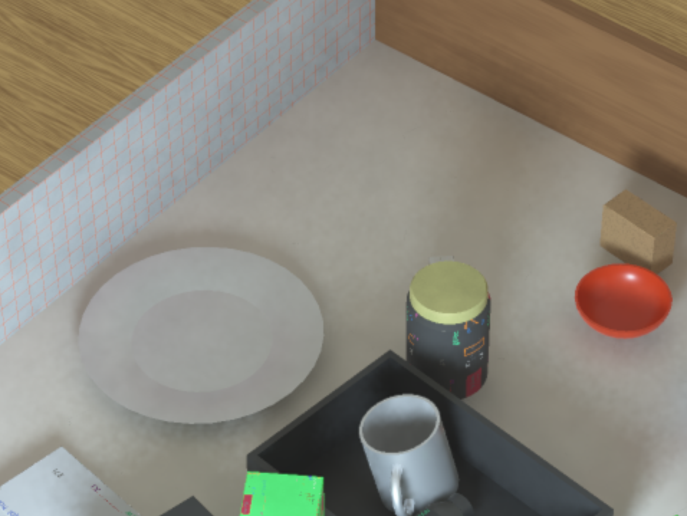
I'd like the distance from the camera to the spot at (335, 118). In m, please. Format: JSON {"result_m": 3.04}
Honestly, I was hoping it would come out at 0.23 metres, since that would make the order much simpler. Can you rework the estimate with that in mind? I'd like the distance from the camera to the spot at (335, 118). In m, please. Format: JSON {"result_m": 3.04}
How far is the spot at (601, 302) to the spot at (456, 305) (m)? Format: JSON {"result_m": 0.24}
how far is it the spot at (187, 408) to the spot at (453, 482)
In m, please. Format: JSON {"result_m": 0.29}
